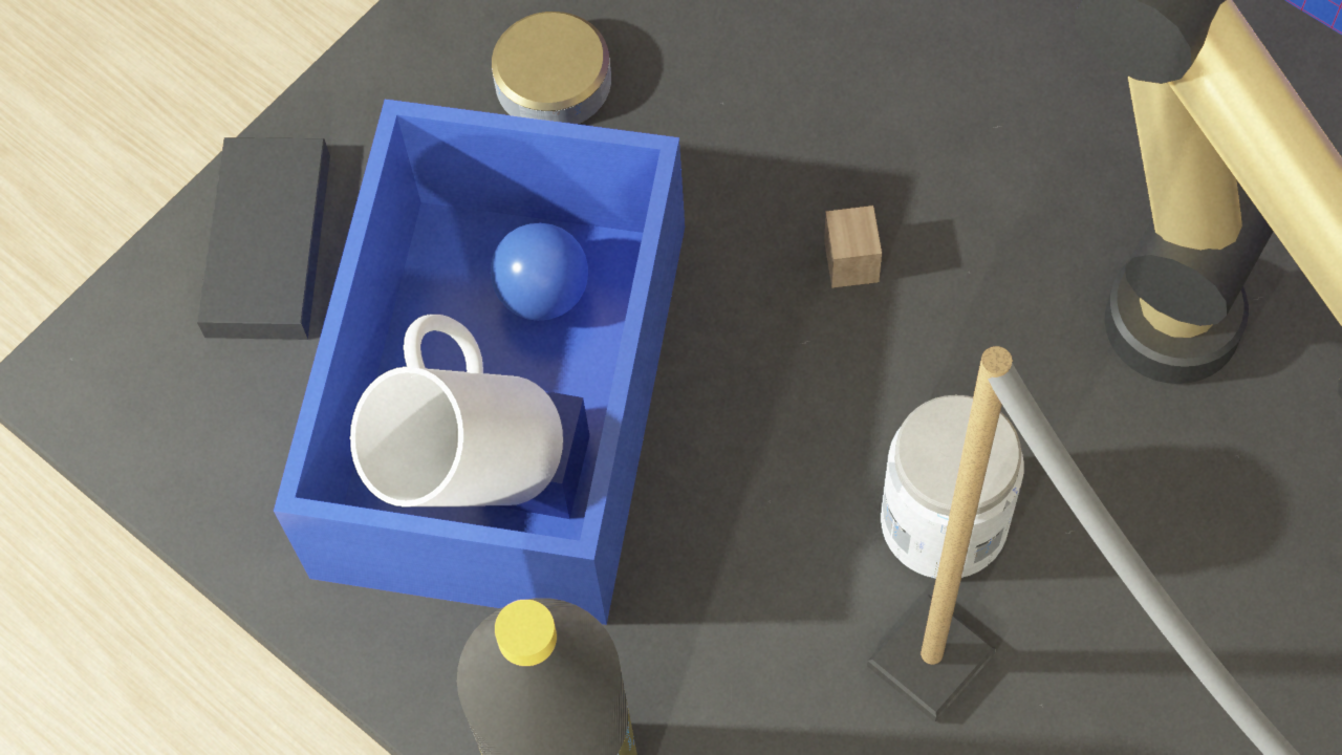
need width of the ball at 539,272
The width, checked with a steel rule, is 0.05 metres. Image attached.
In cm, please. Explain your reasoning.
Actual size ≈ 5.0 cm (as stated)
There's nothing to calculate: the width is 5.0 cm.
